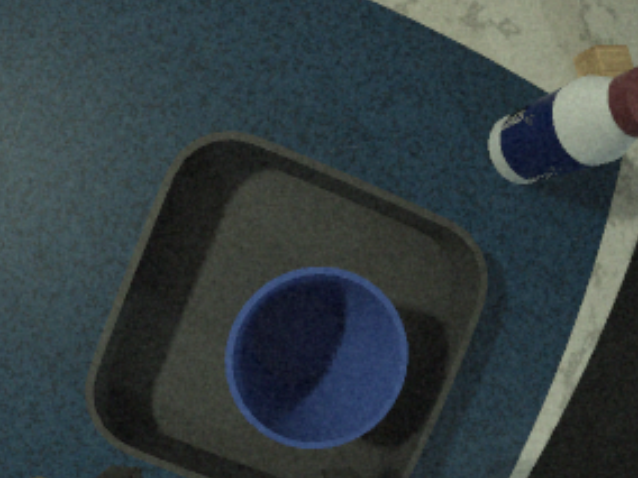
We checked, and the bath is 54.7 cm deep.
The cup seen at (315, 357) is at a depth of 29.3 cm.
